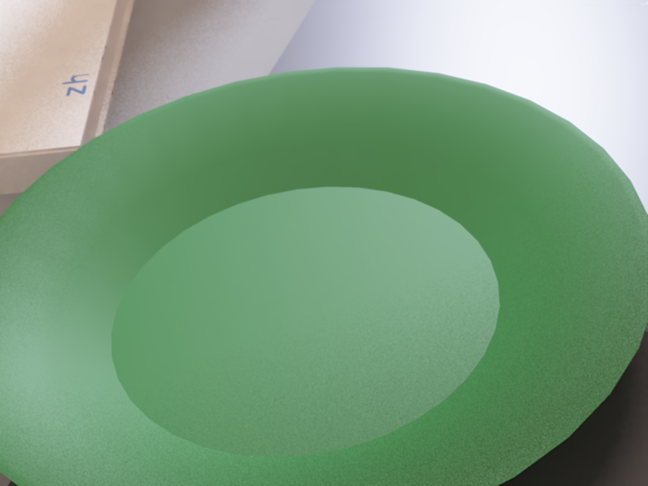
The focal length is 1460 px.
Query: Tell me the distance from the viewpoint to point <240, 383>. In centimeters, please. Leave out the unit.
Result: 36
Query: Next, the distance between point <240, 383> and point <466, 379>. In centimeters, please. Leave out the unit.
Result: 5.6
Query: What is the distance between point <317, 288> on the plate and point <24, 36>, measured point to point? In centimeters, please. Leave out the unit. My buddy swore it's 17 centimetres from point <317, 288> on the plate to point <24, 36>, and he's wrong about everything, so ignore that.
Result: 16.5
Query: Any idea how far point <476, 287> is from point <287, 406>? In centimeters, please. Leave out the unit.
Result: 6
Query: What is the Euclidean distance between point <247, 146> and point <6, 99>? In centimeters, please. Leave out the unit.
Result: 8.7
